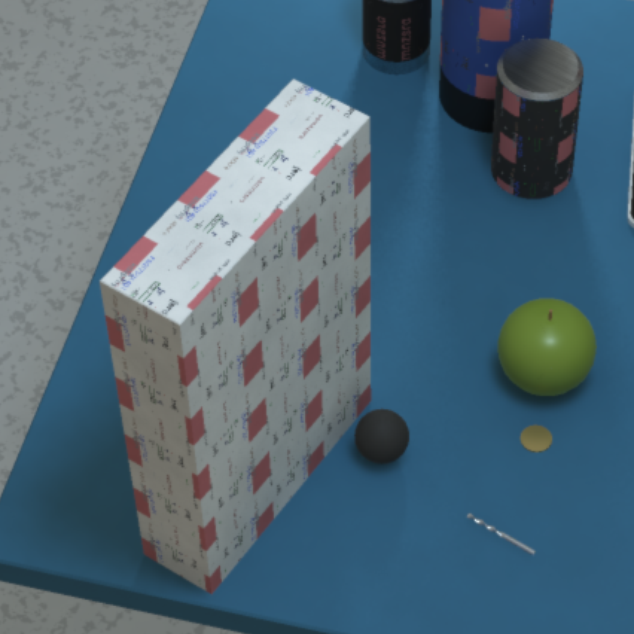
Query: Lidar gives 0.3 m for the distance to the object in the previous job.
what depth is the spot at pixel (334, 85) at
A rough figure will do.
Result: approximately 1.8 m
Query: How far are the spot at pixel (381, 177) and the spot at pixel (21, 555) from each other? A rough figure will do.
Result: approximately 0.4 m
